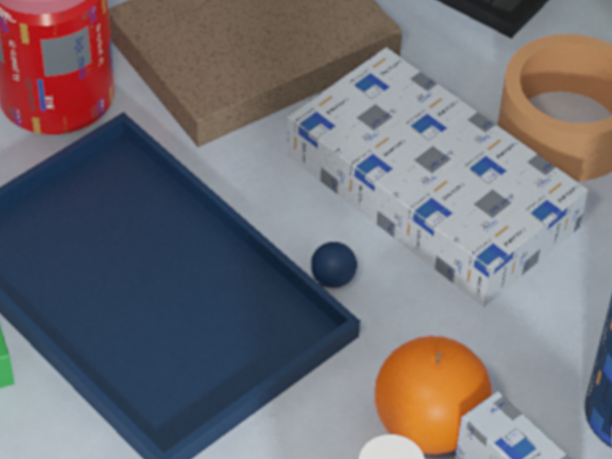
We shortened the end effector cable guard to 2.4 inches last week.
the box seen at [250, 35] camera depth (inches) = 50.8
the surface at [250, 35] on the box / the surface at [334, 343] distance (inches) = 10.5
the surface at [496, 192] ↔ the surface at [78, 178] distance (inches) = 11.2
